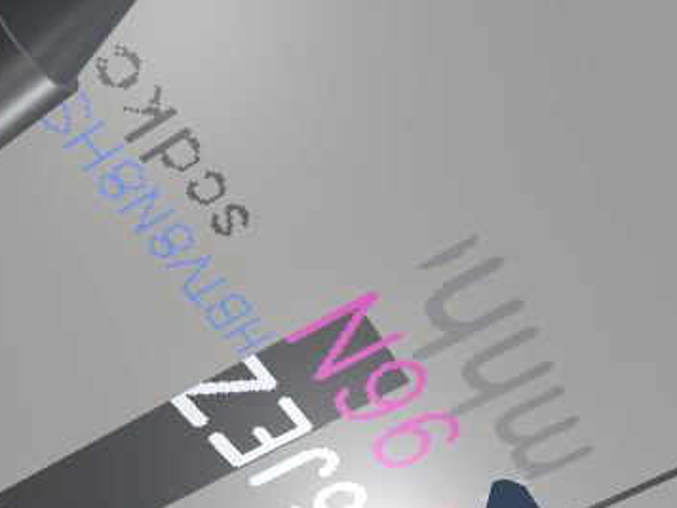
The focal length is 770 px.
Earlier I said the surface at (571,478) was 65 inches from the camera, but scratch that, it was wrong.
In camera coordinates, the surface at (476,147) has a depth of 4.9 inches.
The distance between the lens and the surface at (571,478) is 6.8 inches.
